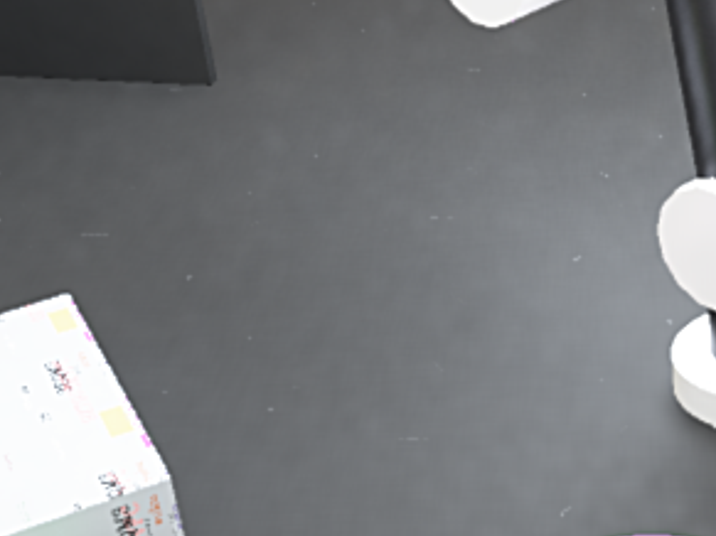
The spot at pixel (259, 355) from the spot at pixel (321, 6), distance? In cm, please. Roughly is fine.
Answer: Around 76cm
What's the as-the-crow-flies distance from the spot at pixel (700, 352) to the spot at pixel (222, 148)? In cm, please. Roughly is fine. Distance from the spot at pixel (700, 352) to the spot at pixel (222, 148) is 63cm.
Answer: 63cm
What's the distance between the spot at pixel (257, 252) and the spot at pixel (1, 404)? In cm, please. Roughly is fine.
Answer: Around 33cm
